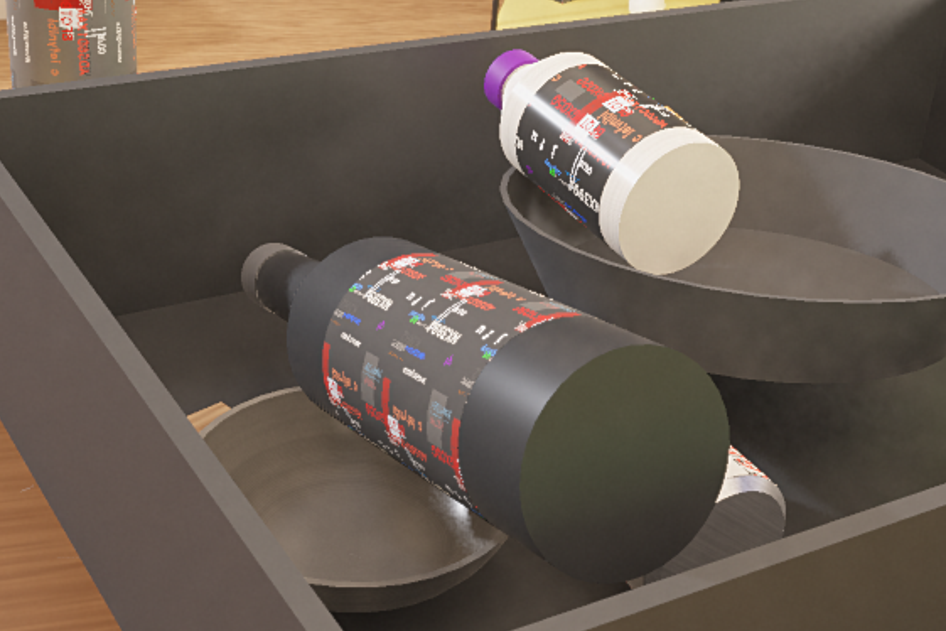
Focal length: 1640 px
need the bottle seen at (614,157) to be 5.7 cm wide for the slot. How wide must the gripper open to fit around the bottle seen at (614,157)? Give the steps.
Depth ≈ 71.2 cm
Edge pixels: (561, 204), (649, 98)
Size in pixels = √((649 - 561)² + (204 - 98)²) = 138 px
True size = depth · size in pixels / focal length = 71.2 · 138 / 1640 = 6.0 cm
